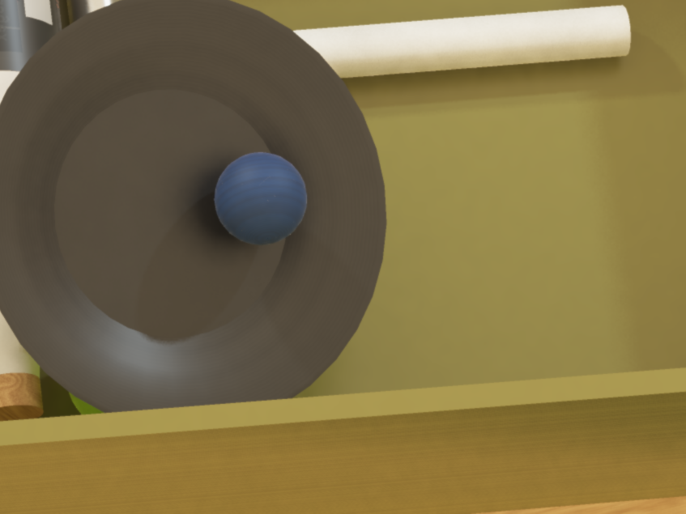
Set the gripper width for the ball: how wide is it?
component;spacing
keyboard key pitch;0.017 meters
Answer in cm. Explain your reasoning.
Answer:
Depth ≈ 219.1 cm
Endpoints: (215, 198), (306, 198)
Apparent span = 306 - 215 = 91 px
Focal length ≈ 4770 px
Actual span = depth * apparent span / focal length = 219.1 * 91 / 4770 = 4.2 cm
